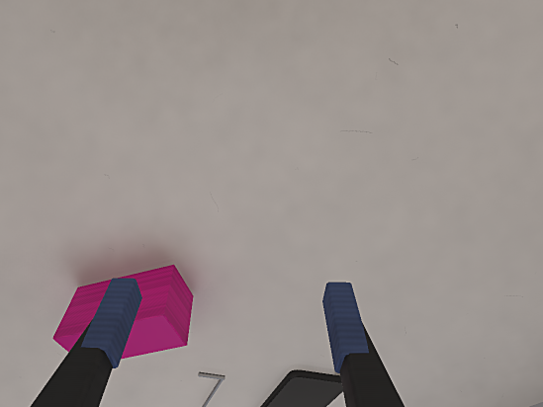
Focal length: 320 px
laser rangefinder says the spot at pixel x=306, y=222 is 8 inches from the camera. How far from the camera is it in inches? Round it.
8 inches

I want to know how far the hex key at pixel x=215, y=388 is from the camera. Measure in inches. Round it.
12 inches

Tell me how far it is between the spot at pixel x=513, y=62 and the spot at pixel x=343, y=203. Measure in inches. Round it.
4 inches

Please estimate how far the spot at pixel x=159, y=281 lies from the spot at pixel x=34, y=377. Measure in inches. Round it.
8 inches

